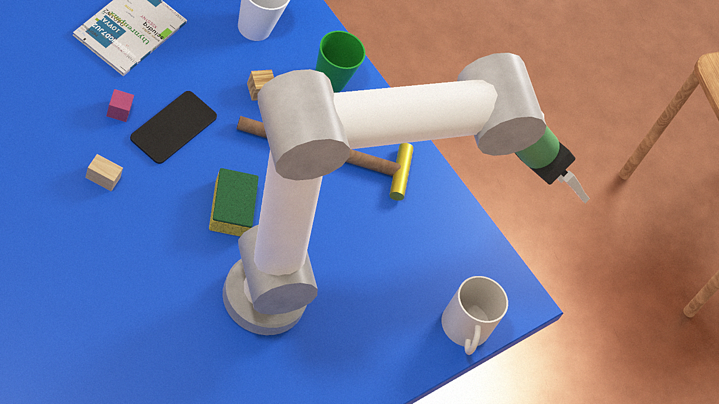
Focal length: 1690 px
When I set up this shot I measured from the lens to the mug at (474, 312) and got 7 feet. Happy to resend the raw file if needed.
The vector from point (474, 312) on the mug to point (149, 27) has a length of 2 feet.
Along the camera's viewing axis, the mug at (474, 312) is 7 feet out.
